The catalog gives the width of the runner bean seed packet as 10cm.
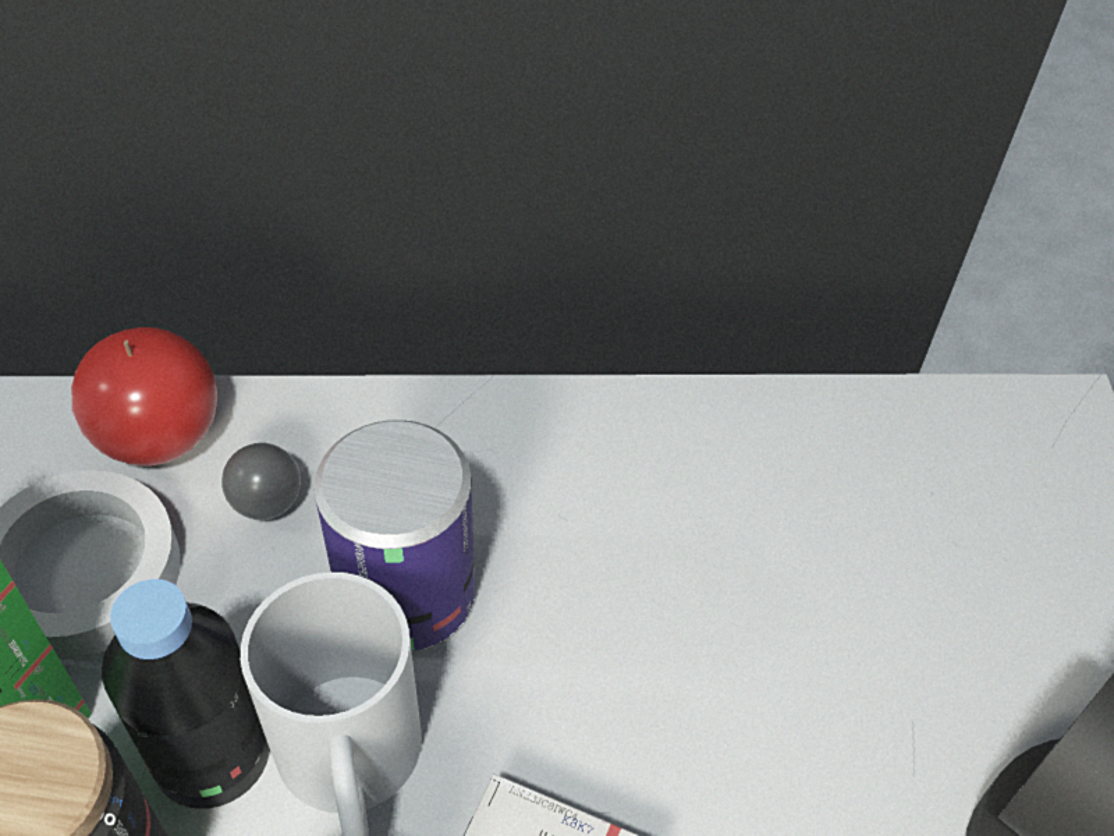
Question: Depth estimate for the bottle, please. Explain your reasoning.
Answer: Physical span: about 5.3 cm
Edge pixels: (123, 722), (240, 664)
Span in the image = sqrt((240 - 123)^2 + (722 - 664)^2) = 131 px
Focal length: about 1280 px
Depth = focal length * physical span / span in the image = 1280 * 5.3 / 131 = 51.8 cm
